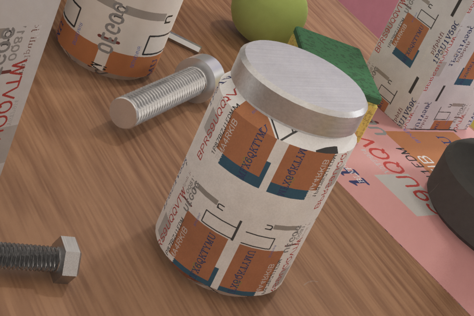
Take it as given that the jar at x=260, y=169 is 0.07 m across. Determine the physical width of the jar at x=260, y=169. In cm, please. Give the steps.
Actual span = 7.0 cm (as stated)
No estimate is needed, so the answer is 7.0 cm.
